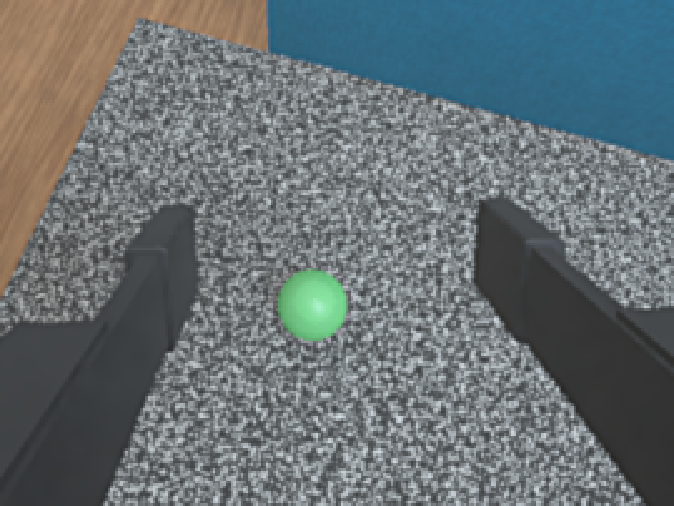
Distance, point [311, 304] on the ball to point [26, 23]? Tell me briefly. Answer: Approximately 116.9 centimetres.
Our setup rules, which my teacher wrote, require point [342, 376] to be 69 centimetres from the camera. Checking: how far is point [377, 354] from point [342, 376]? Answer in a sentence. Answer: They're about 2.5 centimetres apart.
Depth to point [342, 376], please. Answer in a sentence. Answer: It's about 32.1 centimetres away.
